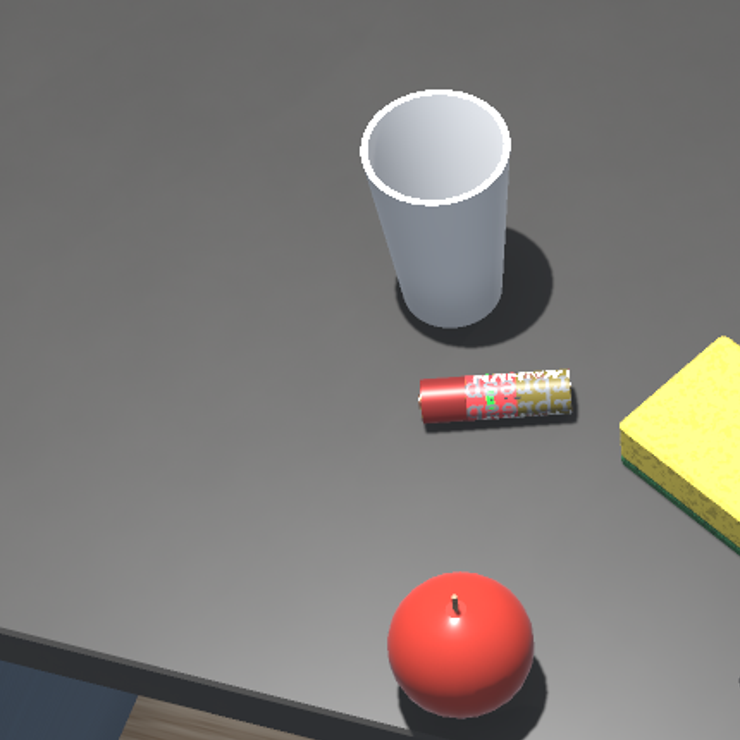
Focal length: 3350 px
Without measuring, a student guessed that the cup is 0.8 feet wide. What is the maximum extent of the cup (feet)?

0.4 feet

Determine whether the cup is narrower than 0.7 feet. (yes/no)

Yes

